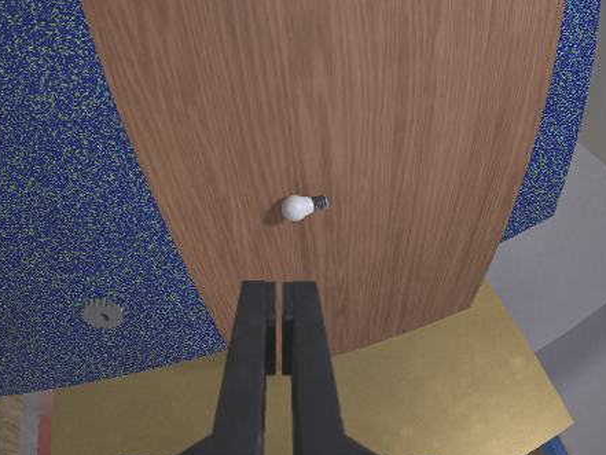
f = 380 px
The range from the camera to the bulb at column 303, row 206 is 10.9 in.
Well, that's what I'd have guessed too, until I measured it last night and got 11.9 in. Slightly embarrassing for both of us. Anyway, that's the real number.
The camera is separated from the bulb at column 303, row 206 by 11.9 in.
